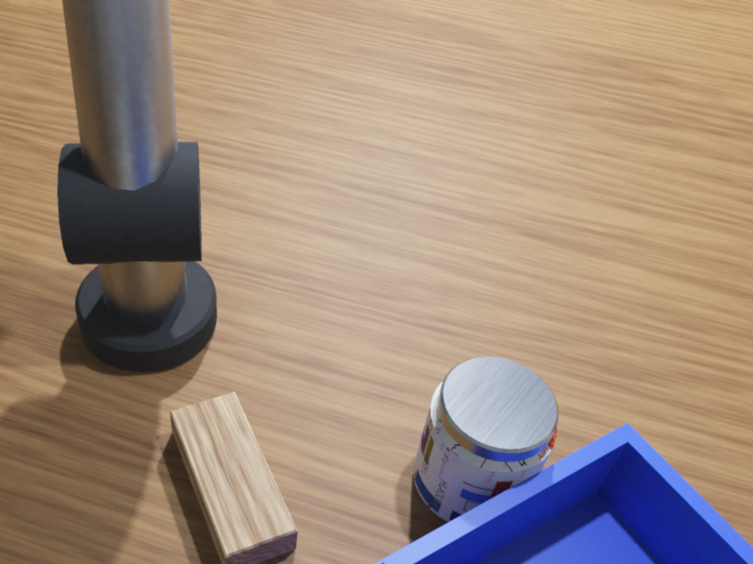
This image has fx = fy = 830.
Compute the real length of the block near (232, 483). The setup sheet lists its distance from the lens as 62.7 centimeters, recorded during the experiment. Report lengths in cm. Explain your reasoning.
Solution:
Distance = 62.7 cm, as given
Edges: (204, 401), (264, 560)
Size in the image = √((264 - 204)² + (560 - 401)²) = 170 px
True size = distance × size in the image / focal length = 62.7 × 170 / 830 = 12.8 cm
